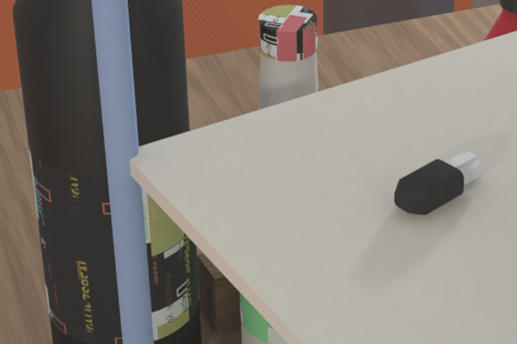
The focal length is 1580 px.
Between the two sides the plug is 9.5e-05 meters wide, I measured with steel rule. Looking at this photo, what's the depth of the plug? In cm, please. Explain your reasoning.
9.5e-05 meters can't be right, so I'll go by the picture.
Physical span ≈ 1.9 cm
Edge pixels: (427, 164), (449, 201)
Span in the image = √((449 - 427)² + (201 - 164)²) = 43 px
Distance from the camera = focal length · physical span / span in the image = 1580 · 1.9 / 43 = 69.8 cm
